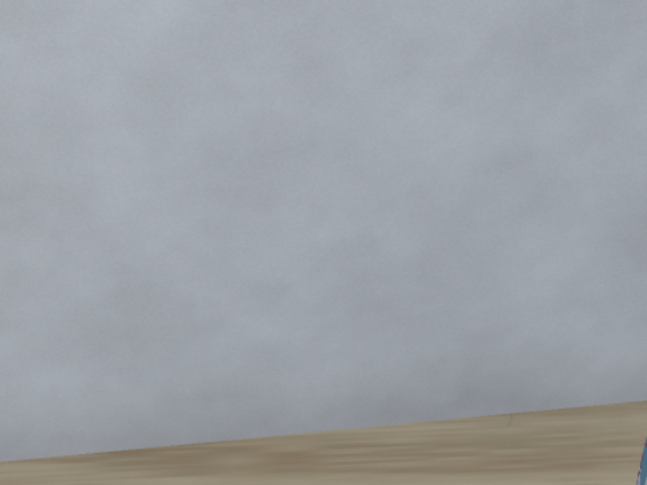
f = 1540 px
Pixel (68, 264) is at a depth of 19 in.
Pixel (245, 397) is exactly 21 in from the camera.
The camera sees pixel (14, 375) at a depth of 20 in.
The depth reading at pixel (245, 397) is 21 in.
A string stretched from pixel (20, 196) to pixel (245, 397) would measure 5 in.
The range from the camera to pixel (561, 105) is 18 in.
